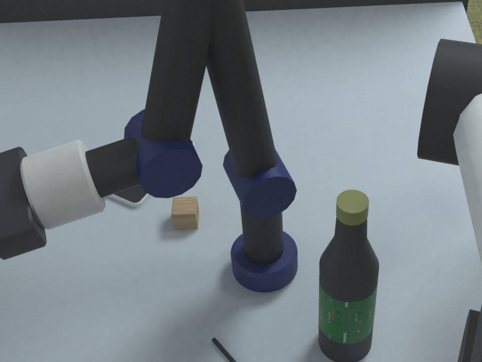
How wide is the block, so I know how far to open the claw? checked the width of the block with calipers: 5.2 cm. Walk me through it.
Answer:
Real size ≈ 5.2 cm (given)
So the width is 5.2 cm.
